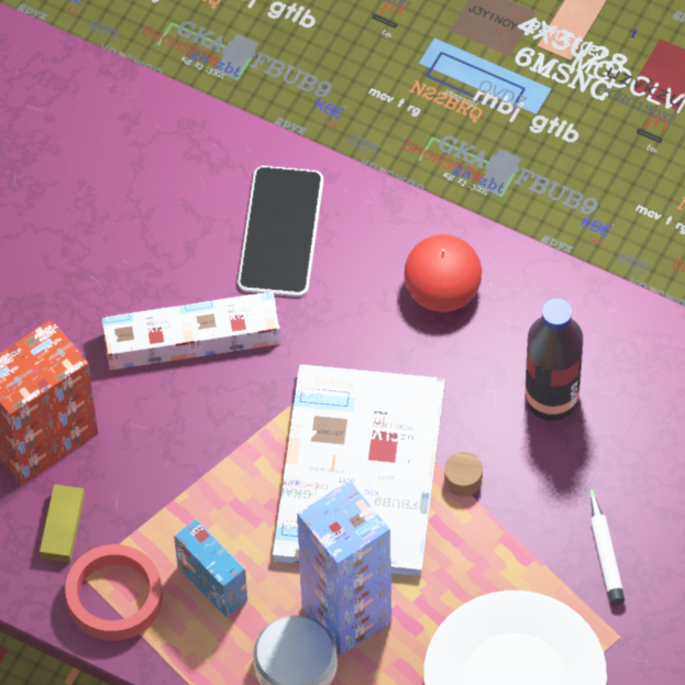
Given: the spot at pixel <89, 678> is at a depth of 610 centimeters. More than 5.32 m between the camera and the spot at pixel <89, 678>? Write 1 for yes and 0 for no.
1
